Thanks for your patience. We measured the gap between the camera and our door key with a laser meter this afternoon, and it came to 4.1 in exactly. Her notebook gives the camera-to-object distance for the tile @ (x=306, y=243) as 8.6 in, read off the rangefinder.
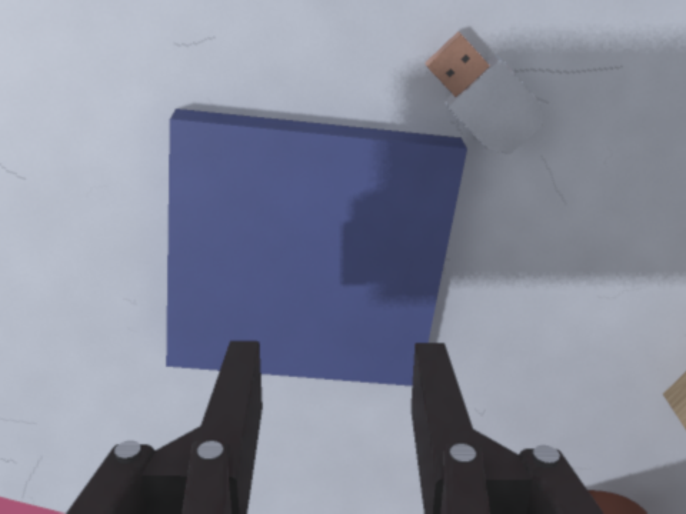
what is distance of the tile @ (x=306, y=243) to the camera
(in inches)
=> 8.6 in
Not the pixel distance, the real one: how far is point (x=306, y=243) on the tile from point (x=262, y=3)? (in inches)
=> 2.6 in
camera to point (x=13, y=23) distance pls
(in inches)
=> 7.8 in
